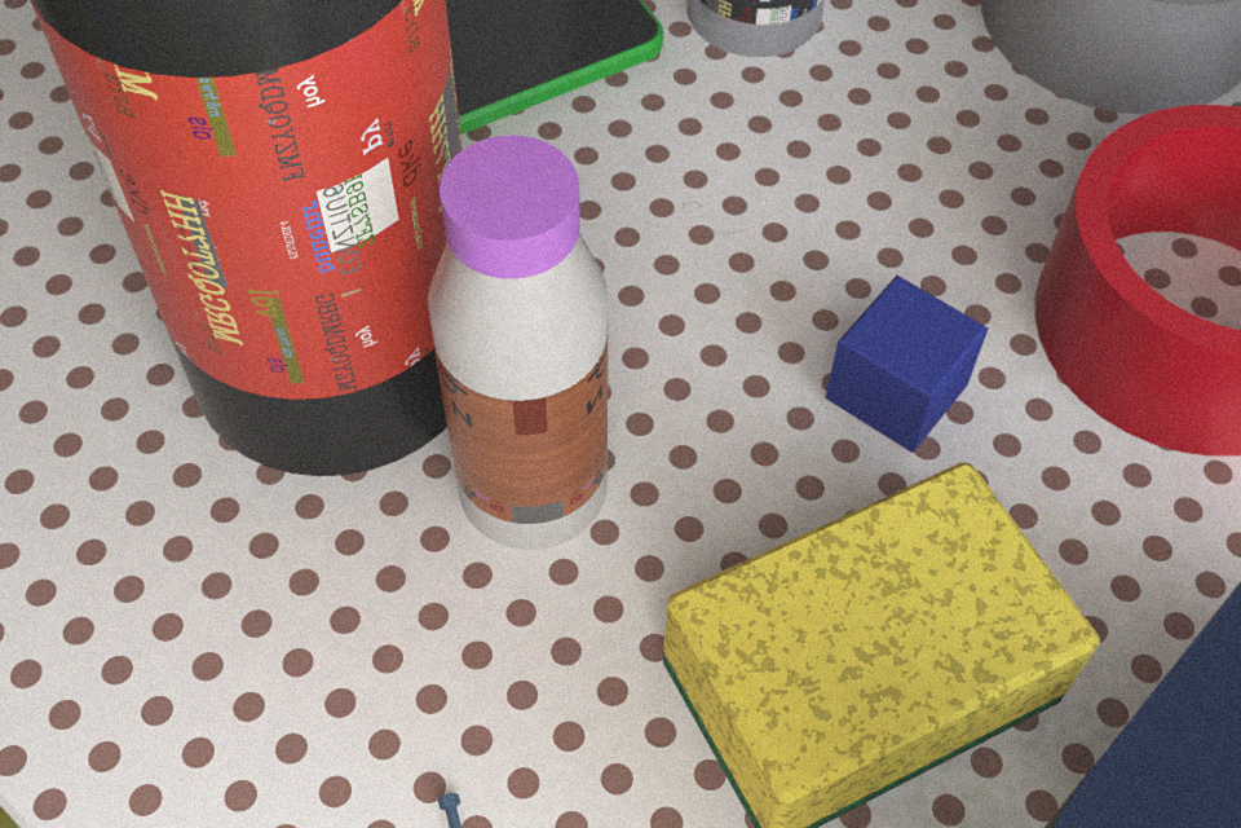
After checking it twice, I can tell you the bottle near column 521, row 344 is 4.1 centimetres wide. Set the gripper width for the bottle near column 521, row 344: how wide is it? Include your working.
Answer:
Actual span ~ 4.1 cm (your figure)
So the width is 4.1 cm.
